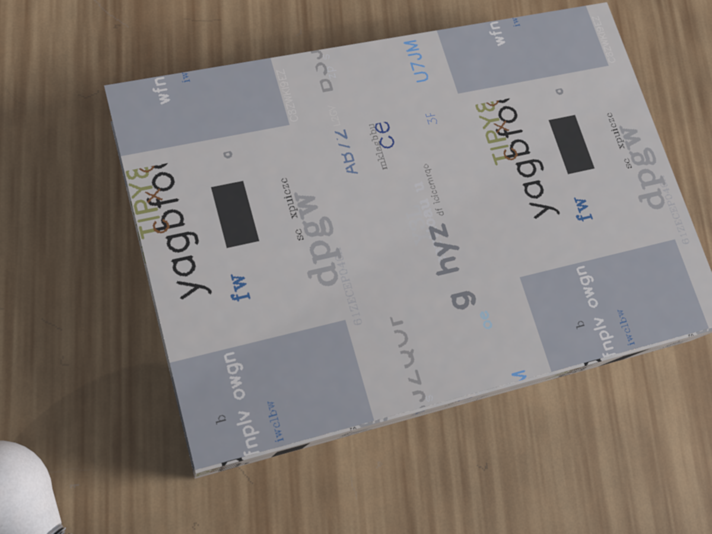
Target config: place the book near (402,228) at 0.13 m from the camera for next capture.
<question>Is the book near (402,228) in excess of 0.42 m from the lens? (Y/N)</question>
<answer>N</answer>
